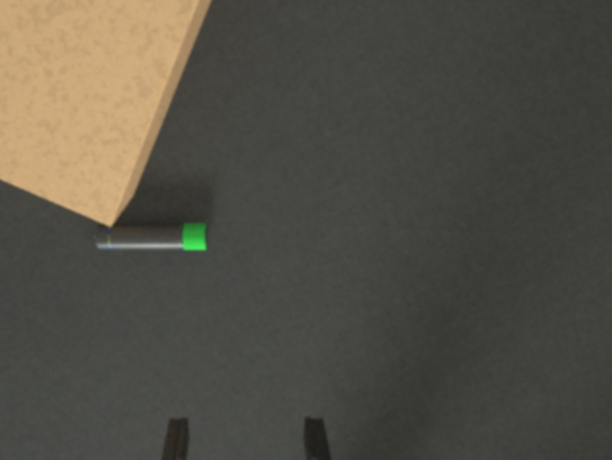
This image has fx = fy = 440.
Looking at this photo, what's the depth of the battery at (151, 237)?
Looks like 6.7 in.

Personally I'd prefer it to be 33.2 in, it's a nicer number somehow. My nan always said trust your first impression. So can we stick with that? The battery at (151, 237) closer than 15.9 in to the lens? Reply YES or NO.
YES

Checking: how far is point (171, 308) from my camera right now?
Roughly 7.6 in.

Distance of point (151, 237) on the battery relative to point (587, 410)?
I'd say 9.5 in.

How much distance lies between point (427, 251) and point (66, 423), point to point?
Around 7.9 in.

